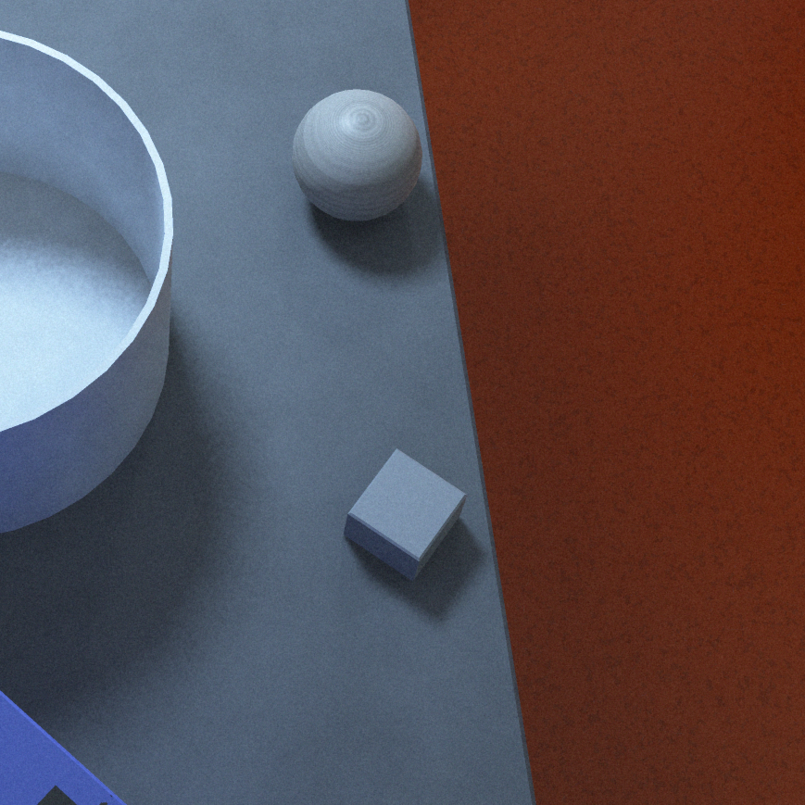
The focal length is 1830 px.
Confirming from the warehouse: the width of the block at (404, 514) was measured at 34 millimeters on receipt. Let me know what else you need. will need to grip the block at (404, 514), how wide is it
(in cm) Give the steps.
Actual size = 3.4 cm, as given
Answer: 3.4 cm
